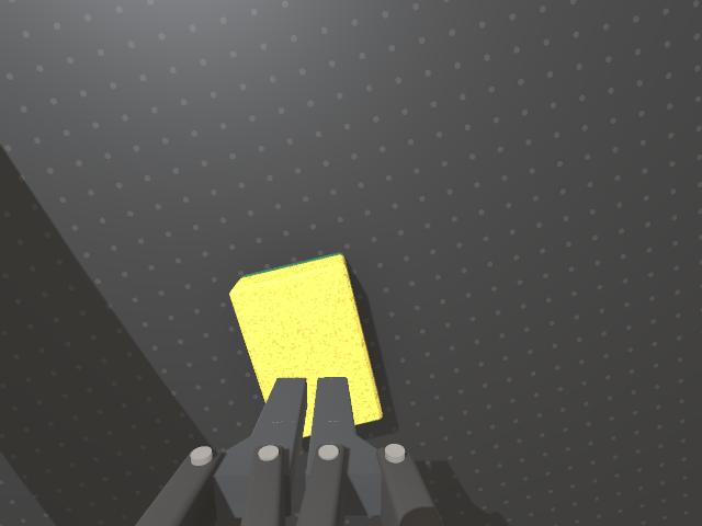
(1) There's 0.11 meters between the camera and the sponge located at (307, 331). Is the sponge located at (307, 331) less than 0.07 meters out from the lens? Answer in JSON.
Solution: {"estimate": false}
